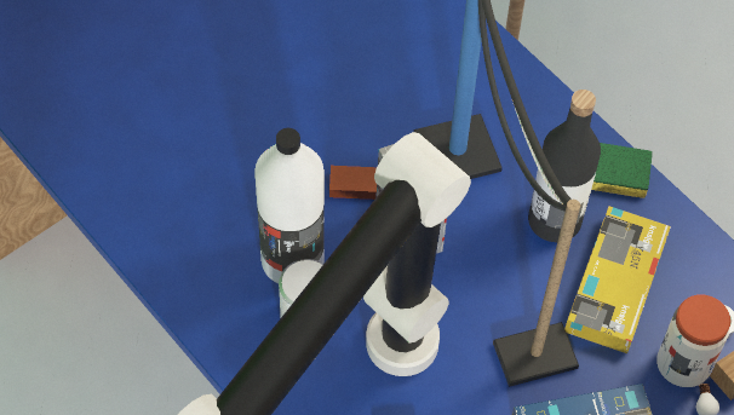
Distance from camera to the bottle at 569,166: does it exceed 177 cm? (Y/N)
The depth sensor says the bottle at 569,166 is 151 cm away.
N

